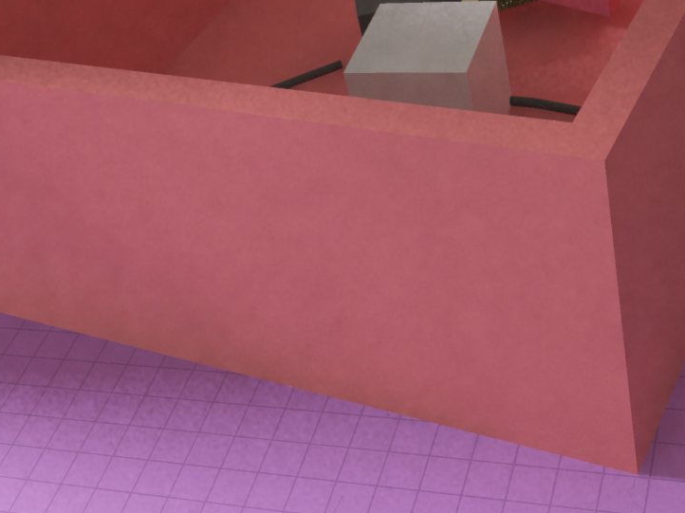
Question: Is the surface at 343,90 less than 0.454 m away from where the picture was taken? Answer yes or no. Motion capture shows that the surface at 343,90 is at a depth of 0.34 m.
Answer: yes

